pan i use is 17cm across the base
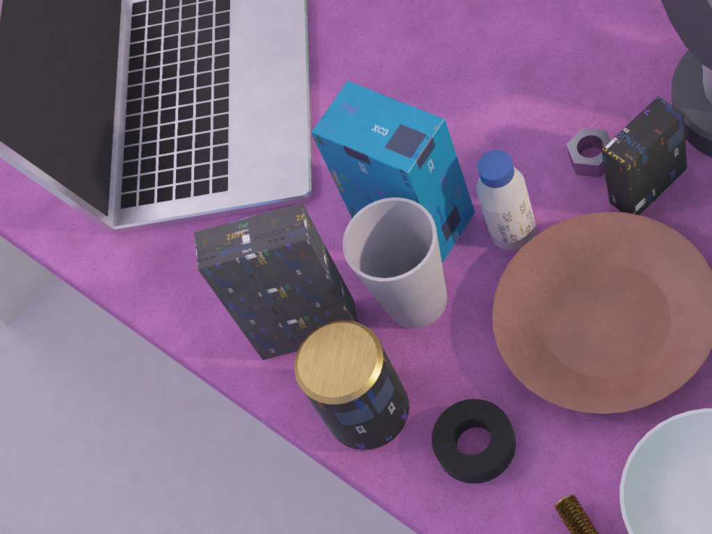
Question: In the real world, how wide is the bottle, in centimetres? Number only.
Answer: 4

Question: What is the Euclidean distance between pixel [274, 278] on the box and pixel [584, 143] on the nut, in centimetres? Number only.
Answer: 33.2

